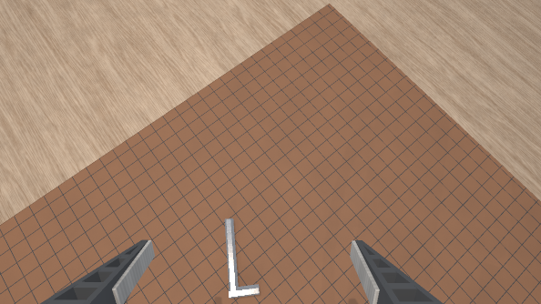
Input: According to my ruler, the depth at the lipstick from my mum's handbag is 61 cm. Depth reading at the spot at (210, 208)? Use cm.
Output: 22 cm
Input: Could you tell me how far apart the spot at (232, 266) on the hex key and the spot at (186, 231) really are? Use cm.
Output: 6 cm
